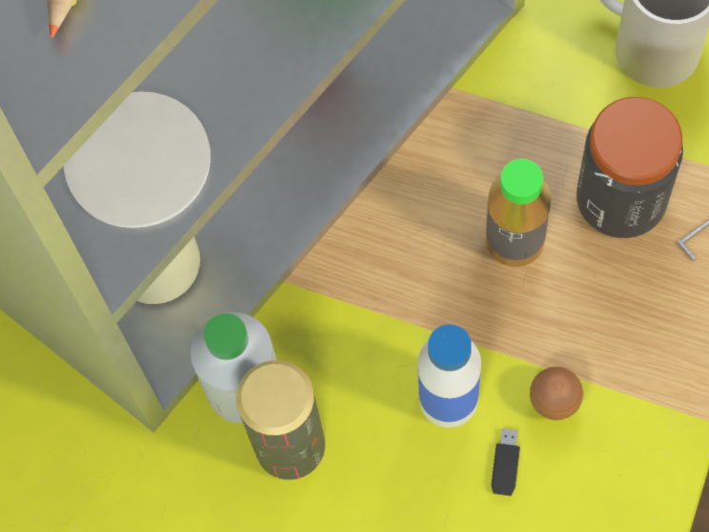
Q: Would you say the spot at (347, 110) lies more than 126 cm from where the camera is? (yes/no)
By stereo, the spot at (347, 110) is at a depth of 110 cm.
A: No.
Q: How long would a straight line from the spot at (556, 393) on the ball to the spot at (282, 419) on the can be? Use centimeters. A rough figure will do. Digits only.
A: 18
